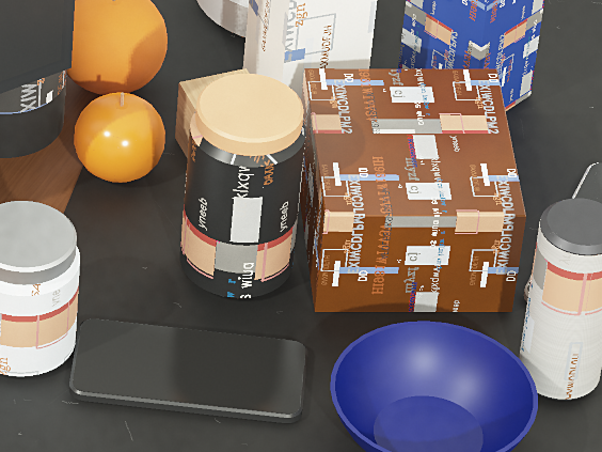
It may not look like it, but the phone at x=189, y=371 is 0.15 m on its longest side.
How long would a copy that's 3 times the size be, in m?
0.45 m

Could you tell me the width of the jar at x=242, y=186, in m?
approx. 0.07 m

